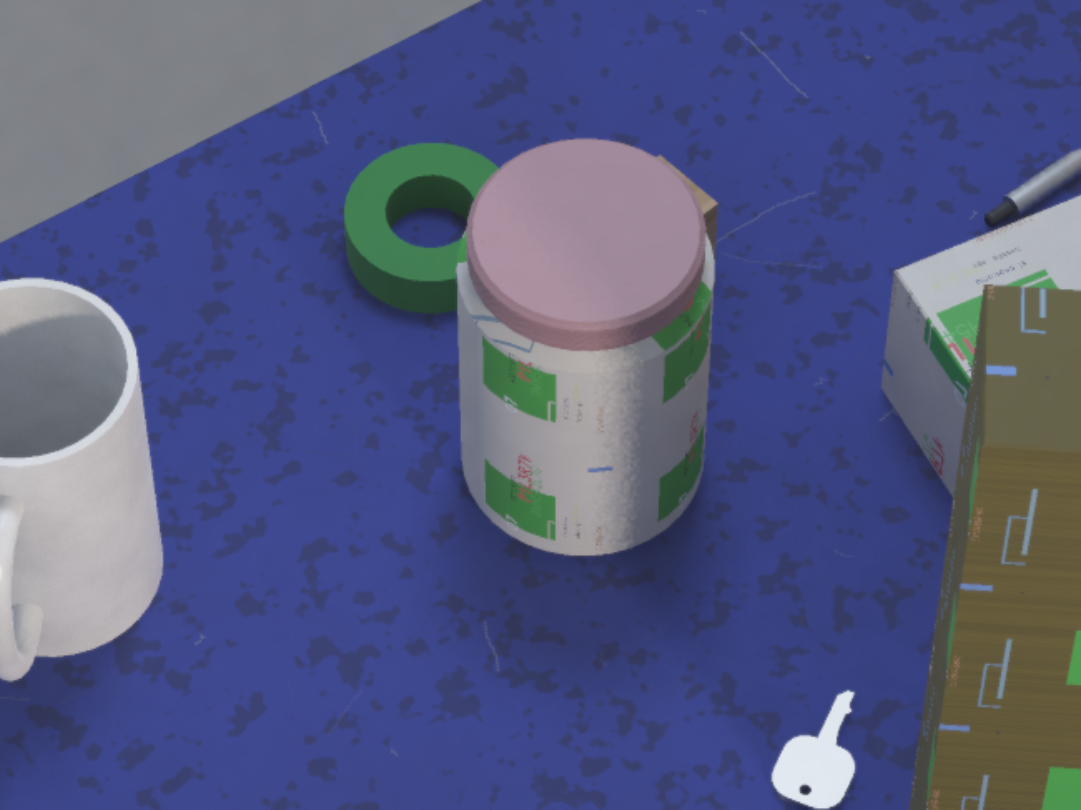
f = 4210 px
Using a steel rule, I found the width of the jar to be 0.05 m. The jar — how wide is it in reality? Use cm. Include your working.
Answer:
Real size ≈ 5.0 cm (from the question)
No estimate is needed, so the answer is 5.0 cm.
